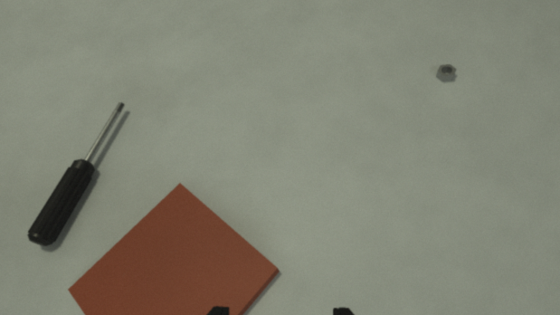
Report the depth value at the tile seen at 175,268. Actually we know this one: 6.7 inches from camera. 6.7 inches
